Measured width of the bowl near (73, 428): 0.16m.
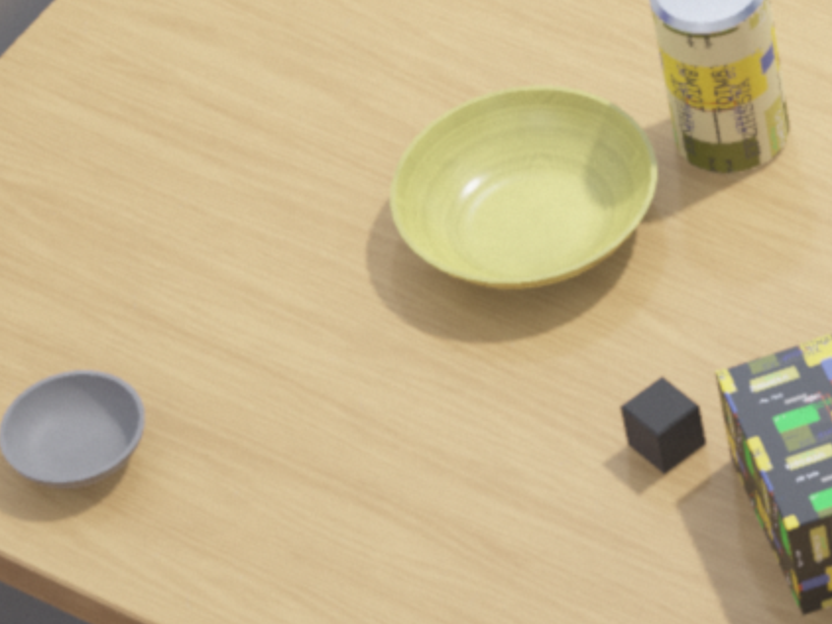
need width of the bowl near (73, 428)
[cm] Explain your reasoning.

Actual span ≈ 16.0 cm, as given
There's nothing to calculate: the width is 16.0 cm.
